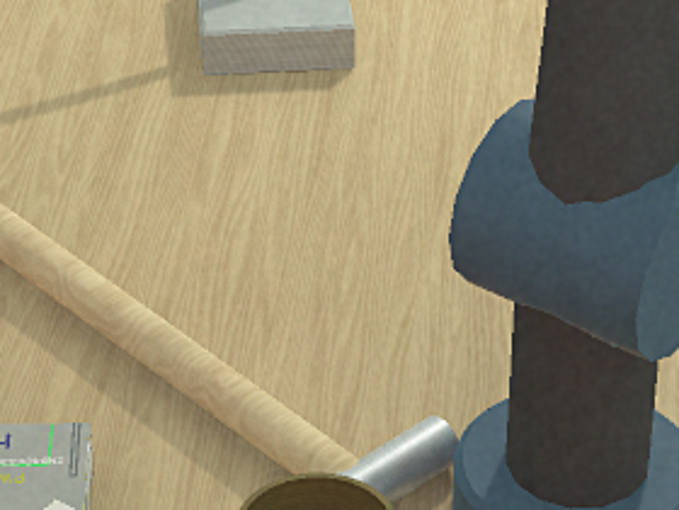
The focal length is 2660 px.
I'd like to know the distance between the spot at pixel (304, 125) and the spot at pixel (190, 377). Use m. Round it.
0.3
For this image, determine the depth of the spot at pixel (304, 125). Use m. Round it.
1.6
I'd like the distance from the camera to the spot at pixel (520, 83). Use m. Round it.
1.6
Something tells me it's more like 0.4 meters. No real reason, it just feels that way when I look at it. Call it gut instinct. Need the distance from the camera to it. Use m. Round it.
1.6
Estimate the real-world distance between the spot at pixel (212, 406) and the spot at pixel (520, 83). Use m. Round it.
0.4
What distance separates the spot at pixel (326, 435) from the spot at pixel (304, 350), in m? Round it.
0.1
